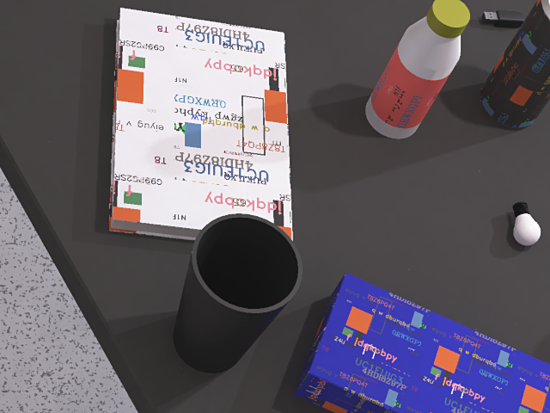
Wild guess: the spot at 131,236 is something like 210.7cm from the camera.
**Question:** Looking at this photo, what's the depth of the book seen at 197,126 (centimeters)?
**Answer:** ~112cm

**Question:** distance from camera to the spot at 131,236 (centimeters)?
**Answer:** ~107.1cm

